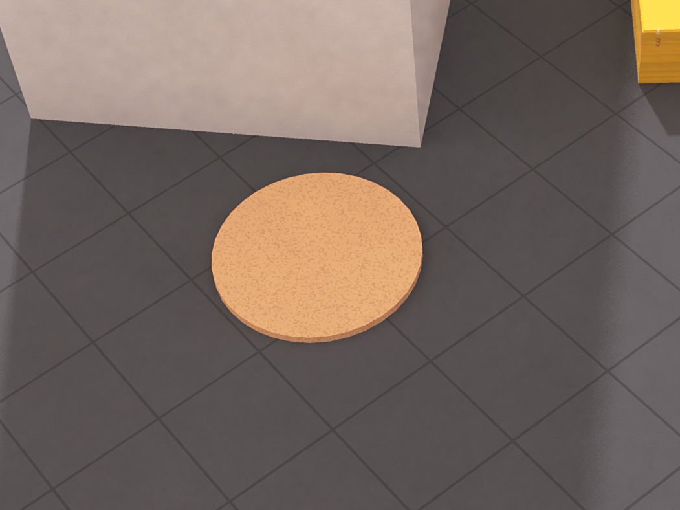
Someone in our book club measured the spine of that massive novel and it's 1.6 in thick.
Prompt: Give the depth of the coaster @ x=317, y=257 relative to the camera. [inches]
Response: 29.2 in

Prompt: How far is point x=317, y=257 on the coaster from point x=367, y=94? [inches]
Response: 3.3 in

